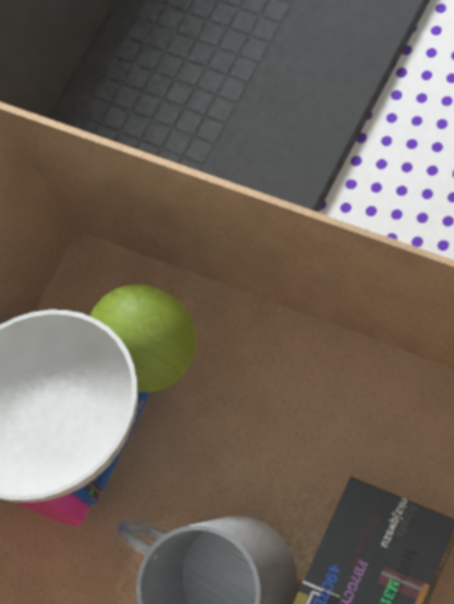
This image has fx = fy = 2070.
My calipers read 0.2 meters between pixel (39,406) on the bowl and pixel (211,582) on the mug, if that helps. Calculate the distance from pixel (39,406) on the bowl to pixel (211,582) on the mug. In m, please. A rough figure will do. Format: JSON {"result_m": 0.2}
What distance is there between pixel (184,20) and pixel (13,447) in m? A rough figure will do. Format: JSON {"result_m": 0.5}
